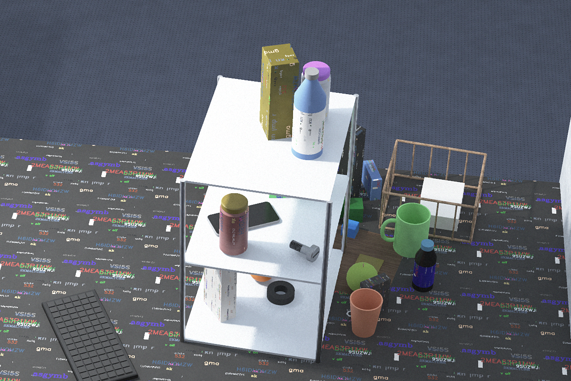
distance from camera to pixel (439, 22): 6.46 metres
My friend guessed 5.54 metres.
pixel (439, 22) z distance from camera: 6.46 metres
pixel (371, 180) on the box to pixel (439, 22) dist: 2.21 metres
